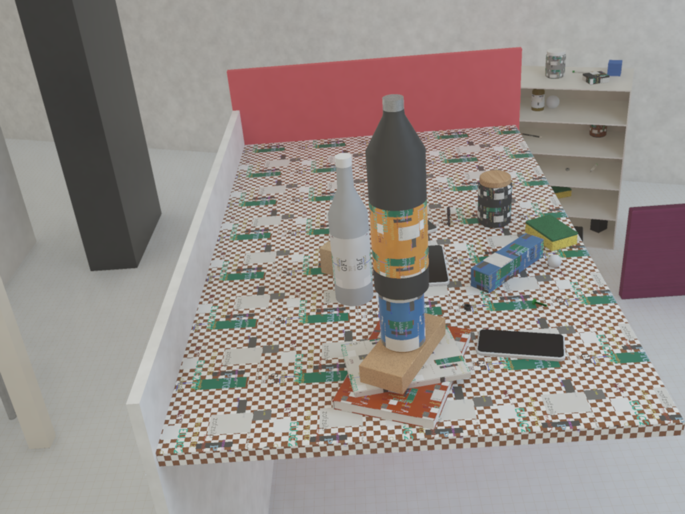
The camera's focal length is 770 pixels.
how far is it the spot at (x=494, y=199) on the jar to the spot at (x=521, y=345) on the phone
Around 0.45 m
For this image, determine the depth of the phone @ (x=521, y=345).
Around 1.35 m
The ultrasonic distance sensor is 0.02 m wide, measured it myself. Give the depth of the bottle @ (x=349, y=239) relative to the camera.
Around 1.44 m
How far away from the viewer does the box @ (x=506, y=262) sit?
Around 1.52 m
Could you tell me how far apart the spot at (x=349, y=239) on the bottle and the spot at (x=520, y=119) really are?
Around 2.1 m
